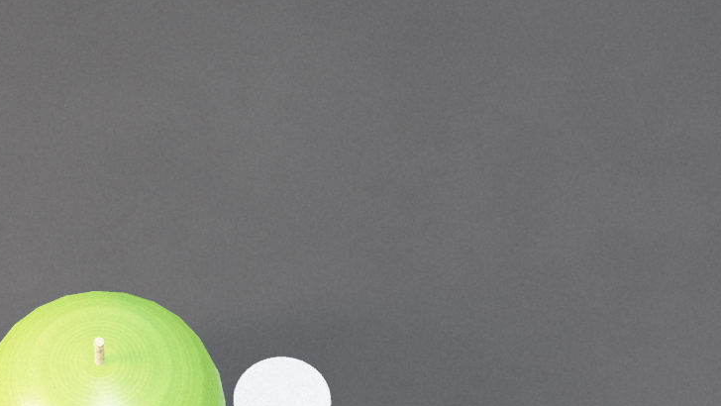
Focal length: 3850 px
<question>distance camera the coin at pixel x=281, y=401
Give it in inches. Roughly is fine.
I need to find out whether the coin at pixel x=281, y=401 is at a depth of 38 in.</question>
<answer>40 in</answer>
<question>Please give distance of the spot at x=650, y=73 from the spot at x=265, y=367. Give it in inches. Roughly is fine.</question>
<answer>6 in</answer>
